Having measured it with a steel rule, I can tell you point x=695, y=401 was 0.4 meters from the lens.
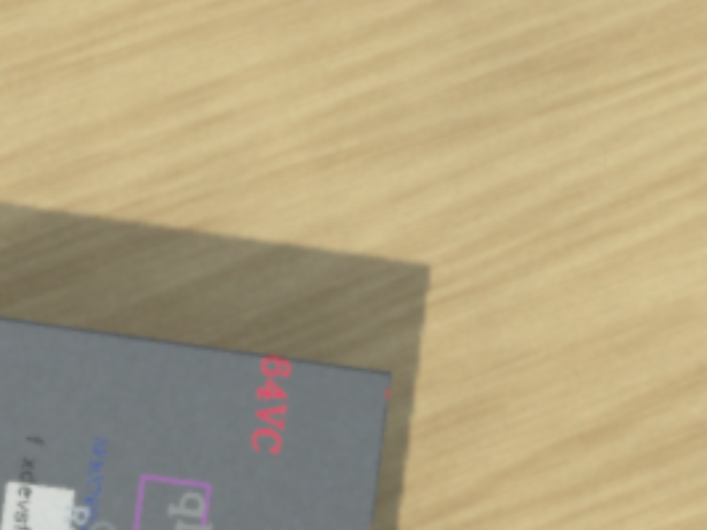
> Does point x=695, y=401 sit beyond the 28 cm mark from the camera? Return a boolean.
true
